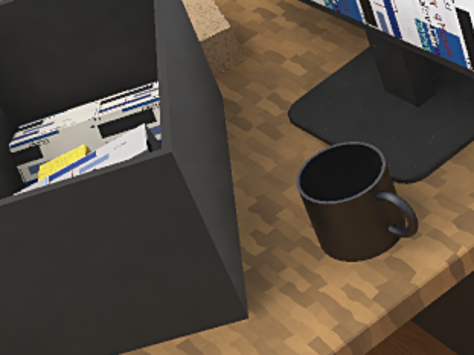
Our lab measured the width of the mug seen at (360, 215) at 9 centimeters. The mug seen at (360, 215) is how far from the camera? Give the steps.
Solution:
True span = 9.0 cm (as stated)
Opposite edges: (312, 221), (392, 181)
Span in pixels = sqrt((392 - 312)^2 + (221 - 181)^2) = 89 px
Focal length ≈ 1350 px
Distance = focal length * true span / span in pixels = 1350 * 9.0 / 89 = 136.5 cm
